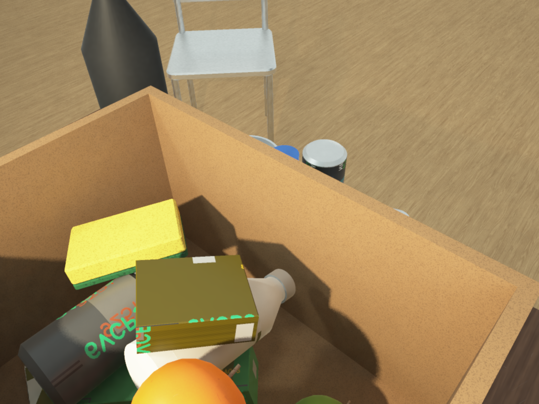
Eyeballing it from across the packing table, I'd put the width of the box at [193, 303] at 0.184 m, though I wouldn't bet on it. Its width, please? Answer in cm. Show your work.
Depth ≈ 31.3 cm
Edge pixels: (136, 307), (254, 300)
Size in pixels = √((254 - 136)² + (307 - 300)²) = 118 px
Focal length ≈ 440 px
Real size = depth × size in pixels / focal length = 31.3 × 118 / 440 = 8.4 cm
